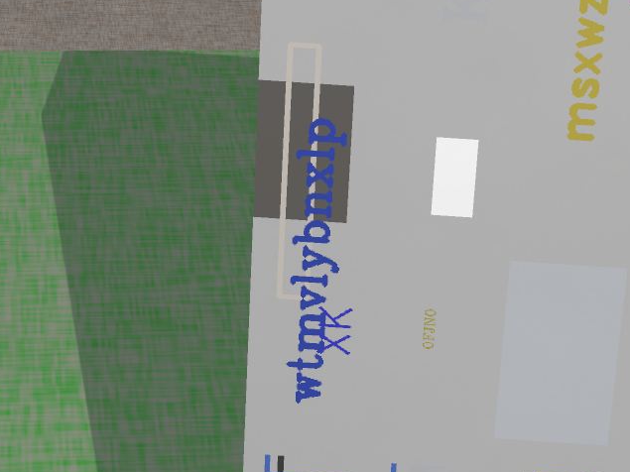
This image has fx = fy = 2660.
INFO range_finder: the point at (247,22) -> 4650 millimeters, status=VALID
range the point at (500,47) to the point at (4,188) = 890 millimeters
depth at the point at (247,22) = 4650 millimeters
